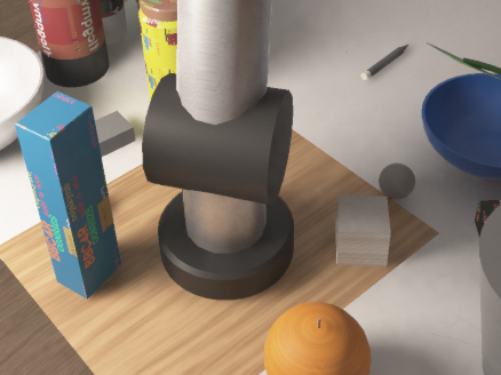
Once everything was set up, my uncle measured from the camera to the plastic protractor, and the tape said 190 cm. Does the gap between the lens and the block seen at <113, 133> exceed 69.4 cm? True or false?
True.

